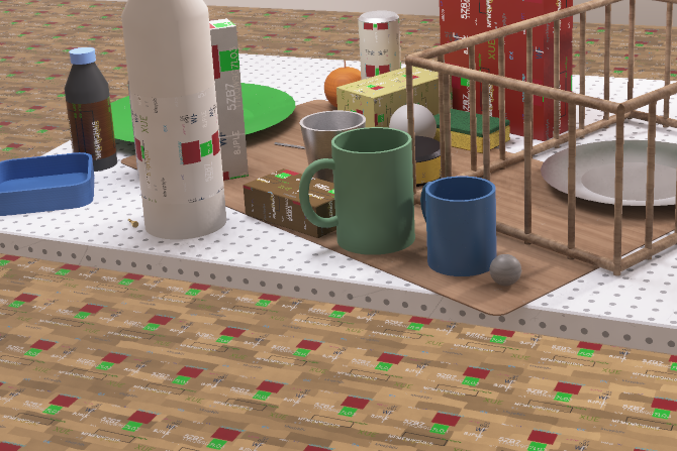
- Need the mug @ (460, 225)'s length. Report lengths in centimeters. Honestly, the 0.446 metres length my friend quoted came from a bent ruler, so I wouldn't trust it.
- 10 cm
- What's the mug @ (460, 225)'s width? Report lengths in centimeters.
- 6.4 cm
